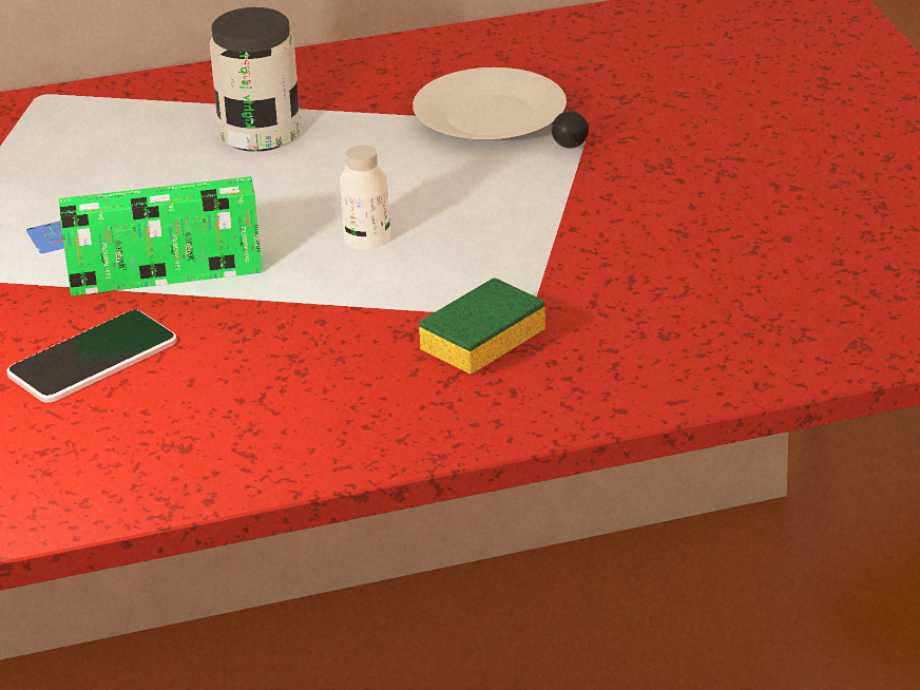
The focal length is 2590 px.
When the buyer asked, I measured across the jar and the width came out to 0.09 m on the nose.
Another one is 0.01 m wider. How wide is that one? 0.1 m
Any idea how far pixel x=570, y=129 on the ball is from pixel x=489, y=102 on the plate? 0.15 m
